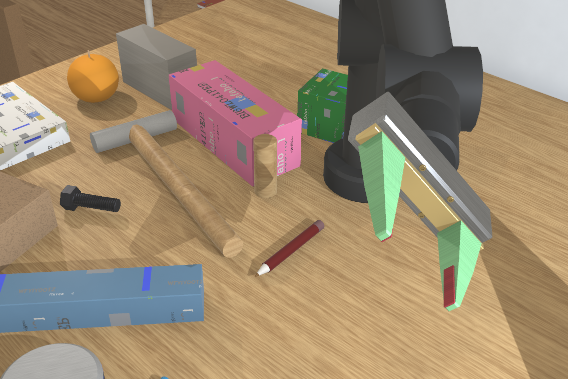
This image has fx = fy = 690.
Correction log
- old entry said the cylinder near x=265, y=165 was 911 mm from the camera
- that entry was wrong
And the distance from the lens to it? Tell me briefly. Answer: Close to 787 mm.
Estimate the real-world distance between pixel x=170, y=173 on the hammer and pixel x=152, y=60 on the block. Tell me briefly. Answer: That's roughly 220 mm.
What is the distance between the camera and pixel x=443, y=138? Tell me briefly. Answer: I'd estimate 521 mm.
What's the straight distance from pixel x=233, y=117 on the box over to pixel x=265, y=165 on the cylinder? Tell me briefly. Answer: roughly 81 mm
